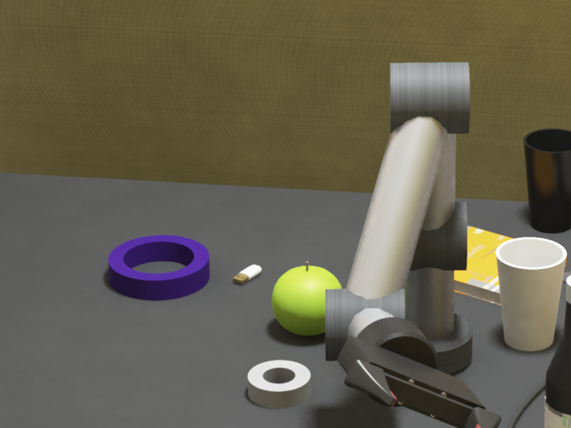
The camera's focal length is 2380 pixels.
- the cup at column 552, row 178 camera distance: 2.6m
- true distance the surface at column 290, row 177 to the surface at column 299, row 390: 0.7m
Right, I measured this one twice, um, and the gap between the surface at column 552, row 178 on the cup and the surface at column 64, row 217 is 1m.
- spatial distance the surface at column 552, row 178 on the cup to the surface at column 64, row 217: 1m
